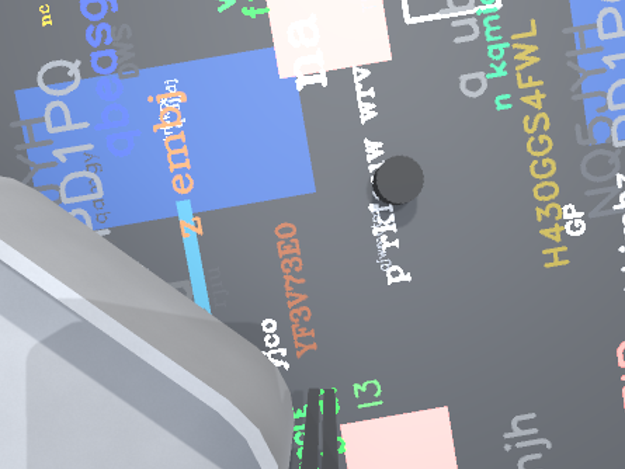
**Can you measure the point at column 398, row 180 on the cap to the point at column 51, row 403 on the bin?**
0.153 m

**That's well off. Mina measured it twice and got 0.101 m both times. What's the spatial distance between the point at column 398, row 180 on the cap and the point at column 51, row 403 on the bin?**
0.101 m

